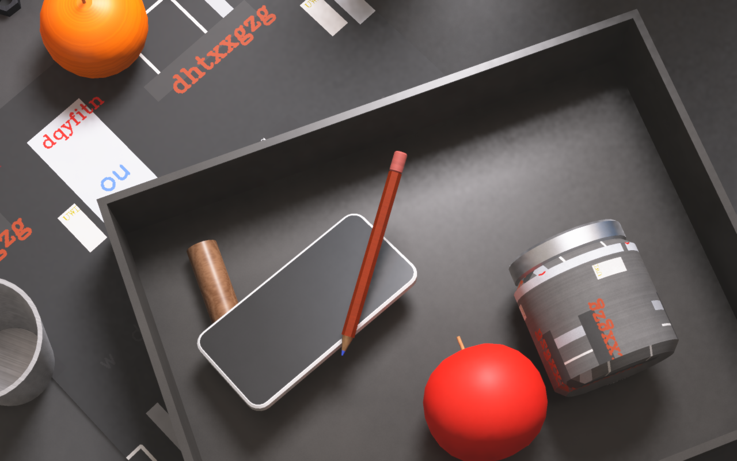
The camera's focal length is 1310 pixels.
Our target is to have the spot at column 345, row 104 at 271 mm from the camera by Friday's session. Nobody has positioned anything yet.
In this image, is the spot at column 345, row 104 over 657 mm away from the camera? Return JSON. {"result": true}
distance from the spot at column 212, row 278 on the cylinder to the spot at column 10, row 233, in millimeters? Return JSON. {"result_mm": 159}
